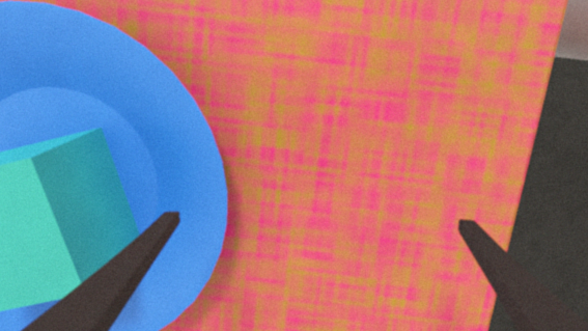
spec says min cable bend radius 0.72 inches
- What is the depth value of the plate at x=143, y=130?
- 8 inches
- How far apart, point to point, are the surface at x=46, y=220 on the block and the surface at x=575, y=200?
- 37 inches
